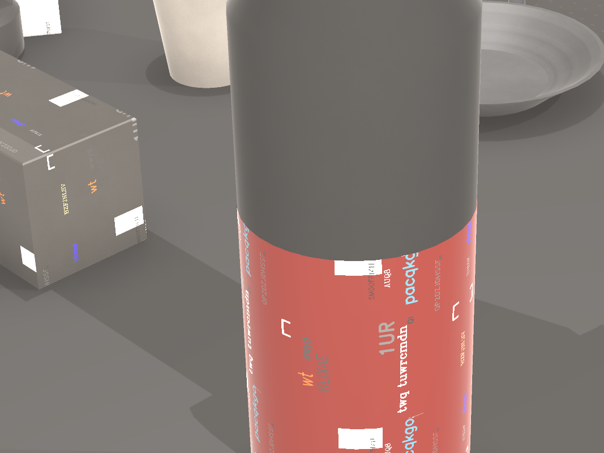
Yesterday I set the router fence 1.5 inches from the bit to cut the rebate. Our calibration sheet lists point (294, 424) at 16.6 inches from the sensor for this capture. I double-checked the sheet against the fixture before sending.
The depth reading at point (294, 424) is 16.6 inches.
